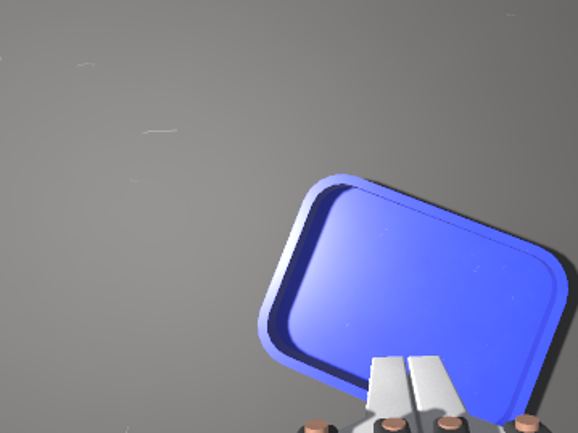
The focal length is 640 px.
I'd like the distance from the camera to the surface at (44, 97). 54.2 centimetres
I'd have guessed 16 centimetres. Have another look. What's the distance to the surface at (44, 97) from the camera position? 54.2 centimetres
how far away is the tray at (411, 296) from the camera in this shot 45.7 centimetres
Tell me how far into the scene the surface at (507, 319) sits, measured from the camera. 43.9 centimetres
